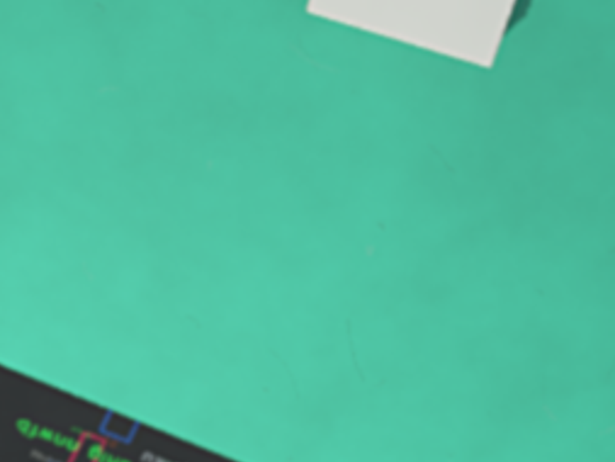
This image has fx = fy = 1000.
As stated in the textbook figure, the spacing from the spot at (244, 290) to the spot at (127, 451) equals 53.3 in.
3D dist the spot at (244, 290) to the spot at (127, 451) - 53.3 in
